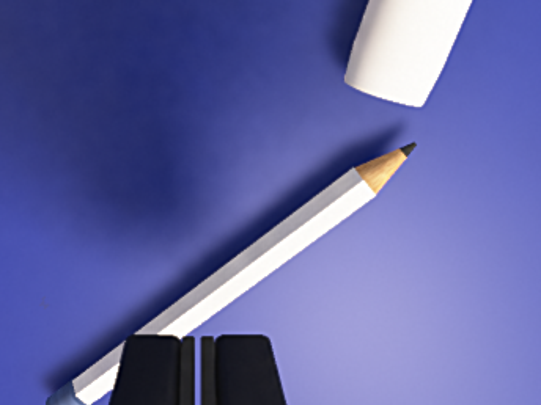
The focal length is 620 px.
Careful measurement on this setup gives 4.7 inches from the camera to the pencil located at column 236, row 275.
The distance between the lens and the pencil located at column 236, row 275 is 4.7 inches.
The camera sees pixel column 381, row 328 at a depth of 5.4 inches.
